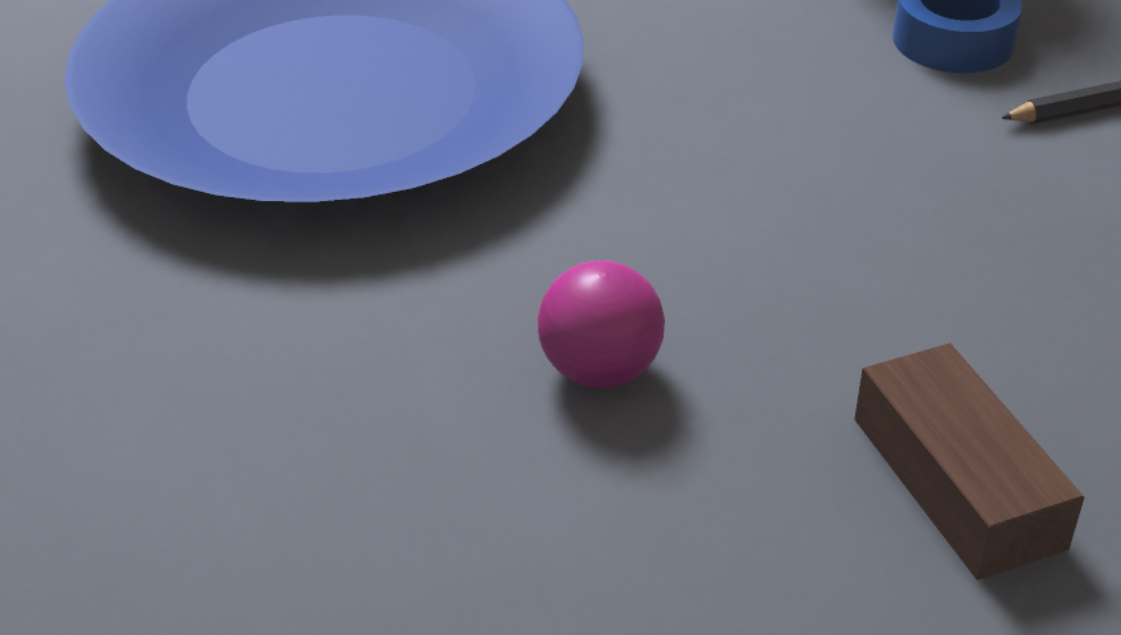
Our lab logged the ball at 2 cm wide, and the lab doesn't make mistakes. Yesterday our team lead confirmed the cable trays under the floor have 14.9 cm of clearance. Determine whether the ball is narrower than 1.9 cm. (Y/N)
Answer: N
